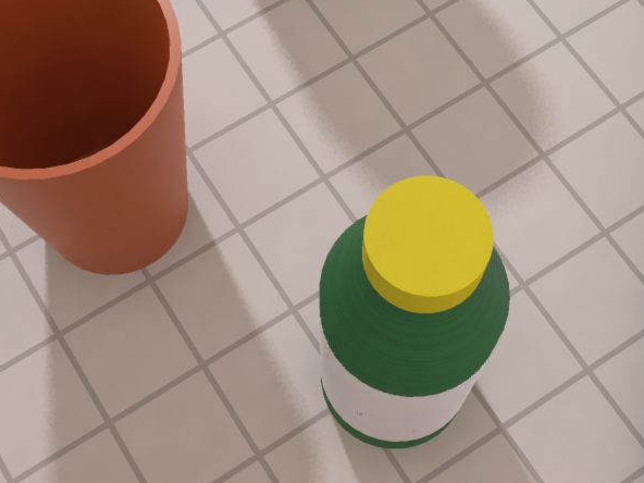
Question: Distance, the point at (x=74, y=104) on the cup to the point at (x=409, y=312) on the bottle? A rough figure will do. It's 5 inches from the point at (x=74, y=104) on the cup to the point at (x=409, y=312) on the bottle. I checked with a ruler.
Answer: 5 inches

